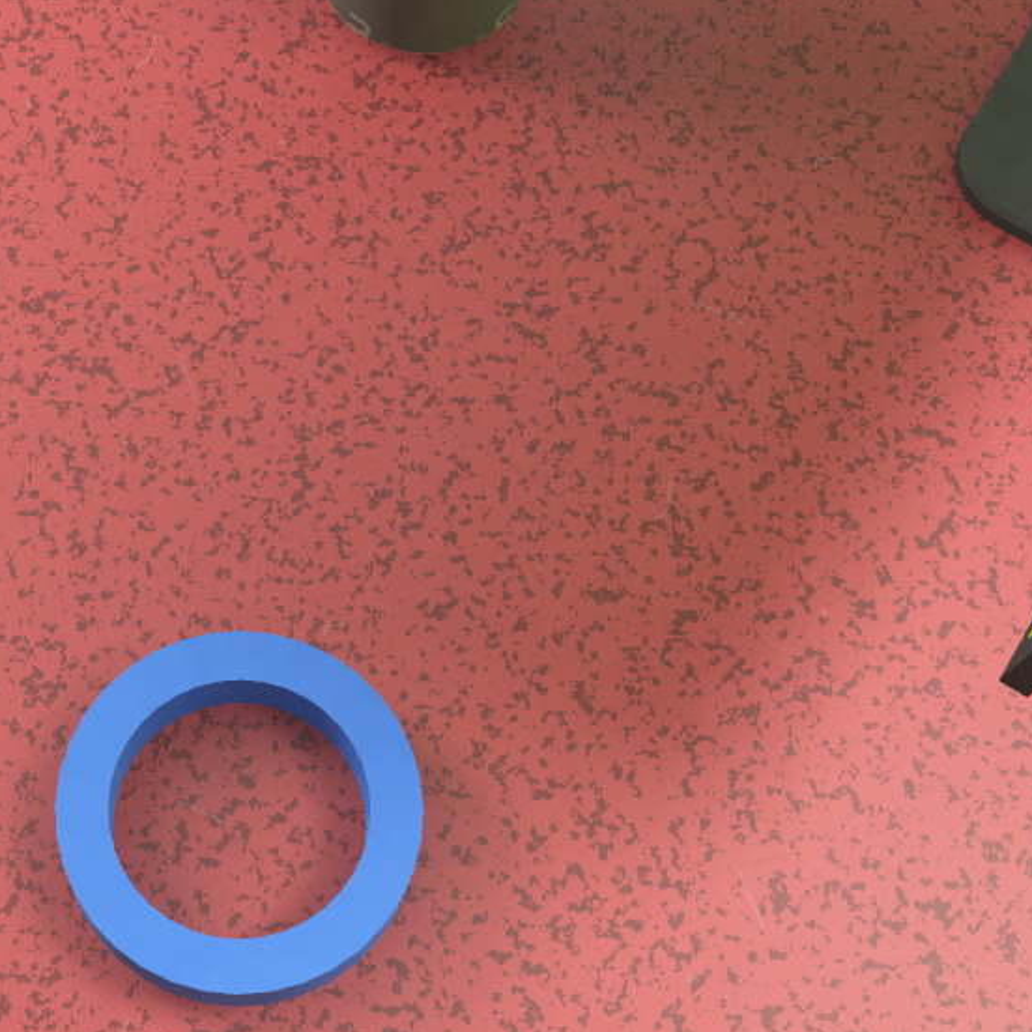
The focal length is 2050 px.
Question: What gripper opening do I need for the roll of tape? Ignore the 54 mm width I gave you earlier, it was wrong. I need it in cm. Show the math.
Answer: Depth ~ 59.1 cm
Edges: (78, 898), (404, 735)
Apparent span = sqrt((404 - 78)**2 + (898 - 735)**2) = 364 px
Physical span = depth * apparent span / focal length = 59.1 * 364 / 2050 = 10.5 cm
